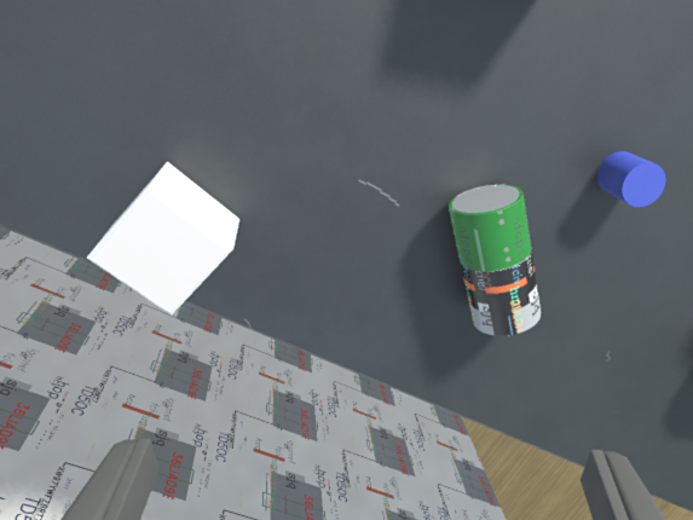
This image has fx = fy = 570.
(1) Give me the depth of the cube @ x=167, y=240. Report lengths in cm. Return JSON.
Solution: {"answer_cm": 17.5}
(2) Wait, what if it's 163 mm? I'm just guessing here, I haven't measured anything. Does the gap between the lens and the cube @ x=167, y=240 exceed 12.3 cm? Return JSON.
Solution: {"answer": true}
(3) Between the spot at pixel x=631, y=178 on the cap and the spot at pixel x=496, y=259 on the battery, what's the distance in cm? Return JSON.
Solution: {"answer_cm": 5.6}
